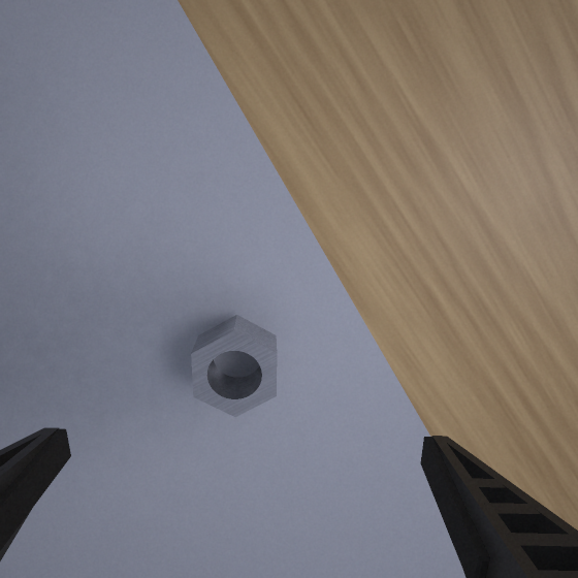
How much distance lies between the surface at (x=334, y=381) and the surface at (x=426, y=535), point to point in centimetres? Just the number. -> 8.1
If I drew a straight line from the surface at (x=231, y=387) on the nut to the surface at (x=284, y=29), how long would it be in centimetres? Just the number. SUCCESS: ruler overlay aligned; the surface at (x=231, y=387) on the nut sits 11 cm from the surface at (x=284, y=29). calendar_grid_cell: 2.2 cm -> 11
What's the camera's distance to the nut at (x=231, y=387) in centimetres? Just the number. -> 13.9
